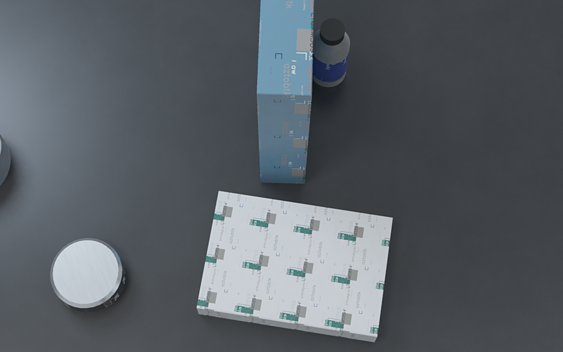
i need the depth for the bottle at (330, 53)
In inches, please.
Approximately 49.6 in.
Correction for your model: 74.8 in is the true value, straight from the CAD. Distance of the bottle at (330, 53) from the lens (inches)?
74.8 in.
